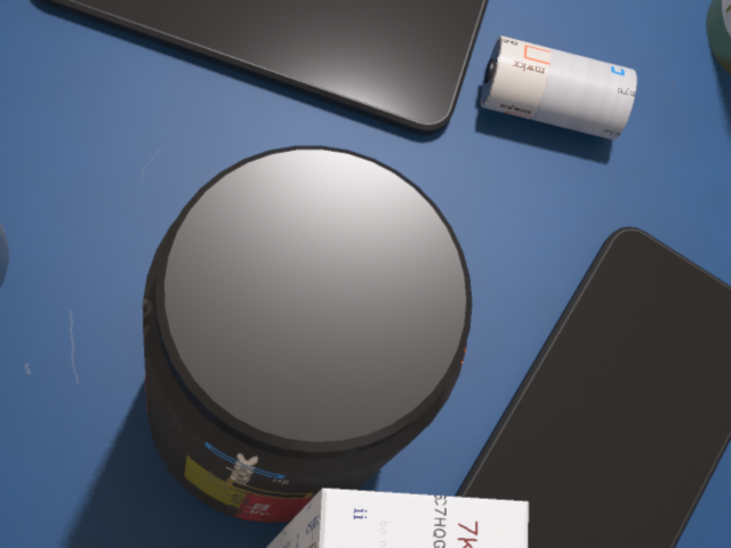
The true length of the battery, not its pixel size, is 2 in.
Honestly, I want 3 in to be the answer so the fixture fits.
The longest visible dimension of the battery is 2 in.
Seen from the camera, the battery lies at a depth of 18 in.
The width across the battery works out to 1 in.
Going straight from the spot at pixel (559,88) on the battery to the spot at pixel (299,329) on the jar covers 7 in.
